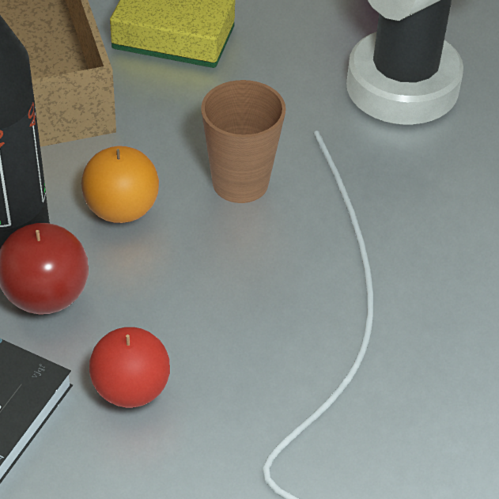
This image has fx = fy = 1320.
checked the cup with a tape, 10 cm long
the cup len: 10 cm.
